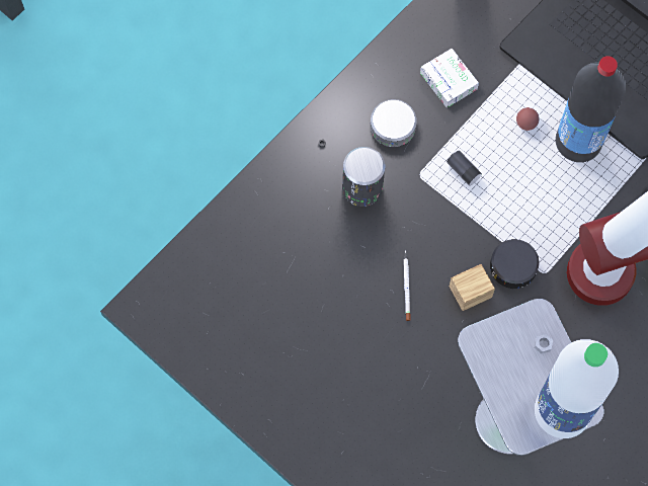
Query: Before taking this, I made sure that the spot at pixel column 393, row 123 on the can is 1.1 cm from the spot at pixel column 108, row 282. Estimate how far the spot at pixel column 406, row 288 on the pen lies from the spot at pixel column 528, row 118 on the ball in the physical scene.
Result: Just about 0.4 m.
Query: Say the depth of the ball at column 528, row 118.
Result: Looks like 2.9 m.
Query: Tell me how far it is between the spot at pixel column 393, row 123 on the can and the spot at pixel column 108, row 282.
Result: That 1.1 cm doesn't fit this picture. I'd estimate 1.1 m.
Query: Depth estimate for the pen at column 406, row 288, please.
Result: The pen at column 406, row 288 sits about 2.8 m away.
